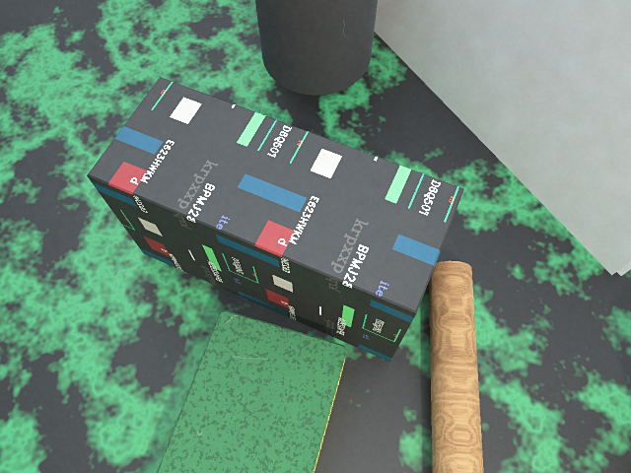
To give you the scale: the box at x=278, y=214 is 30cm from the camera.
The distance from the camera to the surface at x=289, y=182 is 30.9cm.
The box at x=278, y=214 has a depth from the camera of 30cm.
